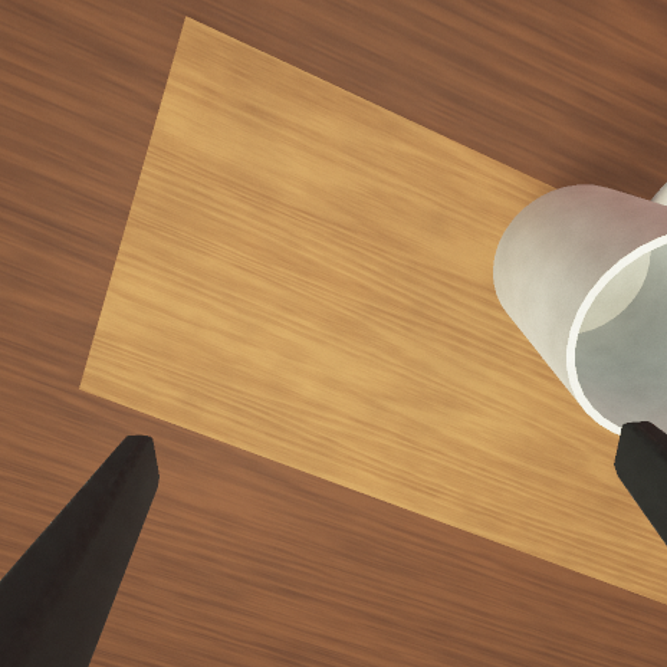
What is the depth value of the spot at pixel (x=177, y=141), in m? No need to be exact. 0.28 meters
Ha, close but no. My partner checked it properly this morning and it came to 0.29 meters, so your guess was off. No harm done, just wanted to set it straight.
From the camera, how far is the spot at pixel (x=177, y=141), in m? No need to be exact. 0.29 meters
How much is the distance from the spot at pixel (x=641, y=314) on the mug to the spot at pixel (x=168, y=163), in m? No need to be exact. 0.26 meters
